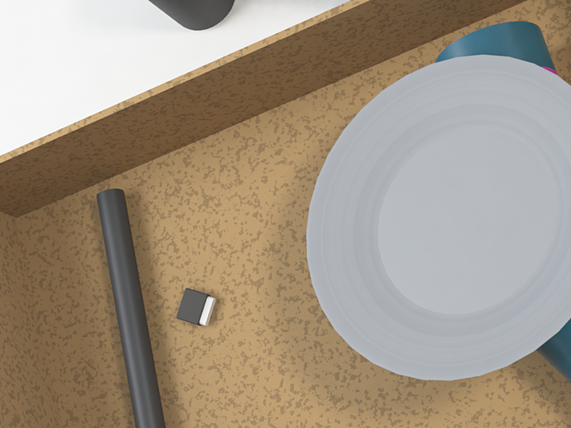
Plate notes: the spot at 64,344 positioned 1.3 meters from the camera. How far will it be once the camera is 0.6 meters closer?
0.7 meters
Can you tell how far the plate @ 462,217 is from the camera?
1.095 meters
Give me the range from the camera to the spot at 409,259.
1.107 meters
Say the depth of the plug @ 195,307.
1.25 meters
